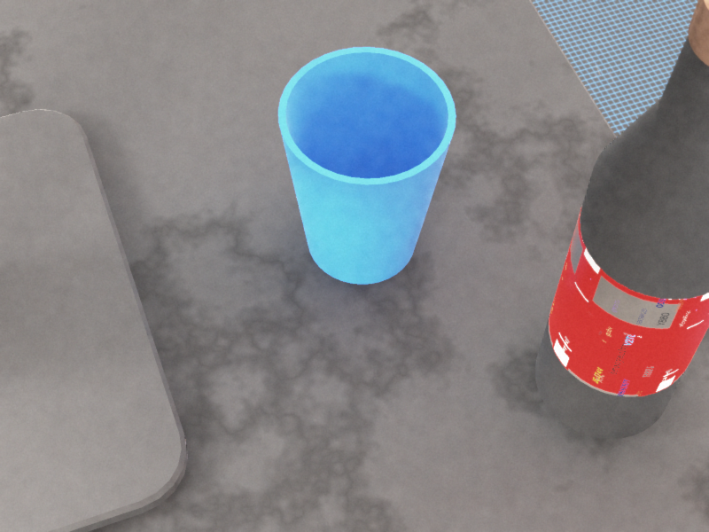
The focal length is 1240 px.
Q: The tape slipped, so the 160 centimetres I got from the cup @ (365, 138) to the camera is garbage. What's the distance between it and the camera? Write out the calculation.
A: Physical size ≈ 6.8 cm
Opposite edges: (282, 137), (434, 188)
Size in pixels = √((434 - 282)² + (188 - 137)²) = 160 px
Distance from the camera = focal length × physical size / size in pixels = 1240 × 6.8 / 160 = 52.7 cm
